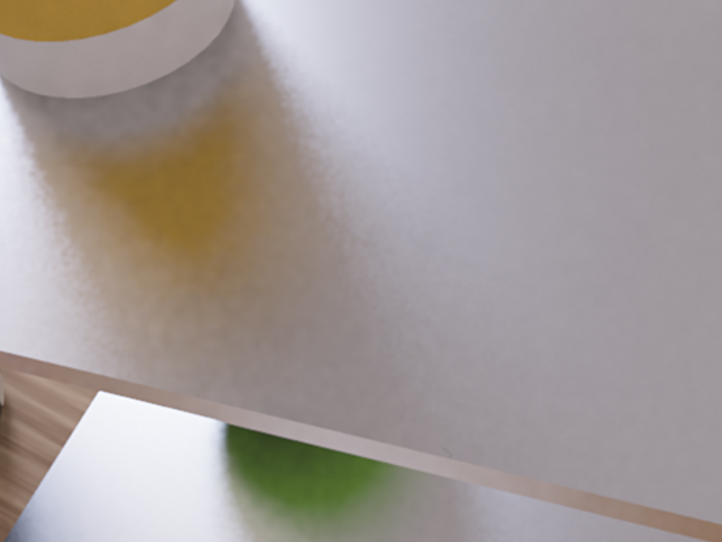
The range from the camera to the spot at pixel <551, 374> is 0.265 m.
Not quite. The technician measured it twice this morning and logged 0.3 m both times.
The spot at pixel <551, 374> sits 0.3 m from the camera.
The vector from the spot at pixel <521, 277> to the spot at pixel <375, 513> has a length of 0.195 m.
